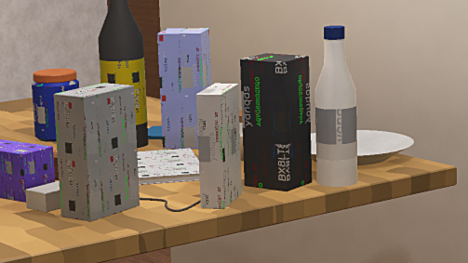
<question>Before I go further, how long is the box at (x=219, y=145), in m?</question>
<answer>0.17 m</answer>
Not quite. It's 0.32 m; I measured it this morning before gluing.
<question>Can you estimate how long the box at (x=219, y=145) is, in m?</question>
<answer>0.32 m</answer>
